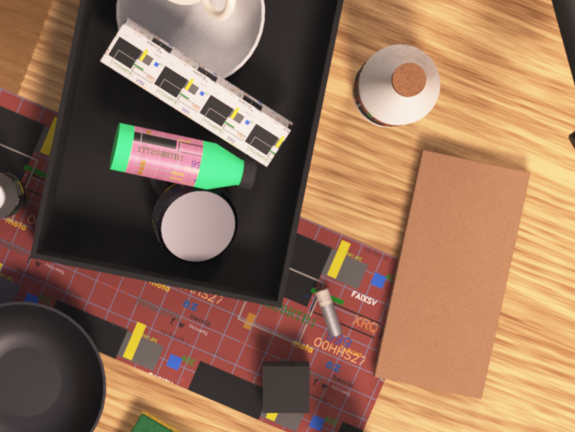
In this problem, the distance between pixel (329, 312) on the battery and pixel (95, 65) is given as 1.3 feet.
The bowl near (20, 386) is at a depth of 7 feet.
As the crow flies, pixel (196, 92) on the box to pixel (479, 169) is 1.1 feet.
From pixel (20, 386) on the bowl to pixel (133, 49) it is 1.4 feet.
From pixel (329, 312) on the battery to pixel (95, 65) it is 1.3 feet.
